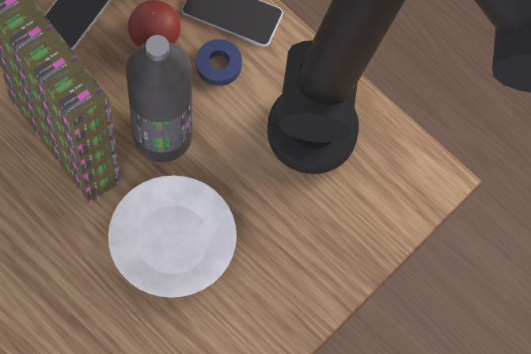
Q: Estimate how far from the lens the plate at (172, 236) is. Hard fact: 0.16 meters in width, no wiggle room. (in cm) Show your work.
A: Physical size ≈ 16.0 cm (given)
Edges: (108, 236), (236, 236)
Size in pixels = 236 − 108 = 128 px
Focal length ≈ 1580 px
Depth = focal length × physical size ÷ size in pixels = 1580 × 16.0 ÷ 128 = 197.5 cm
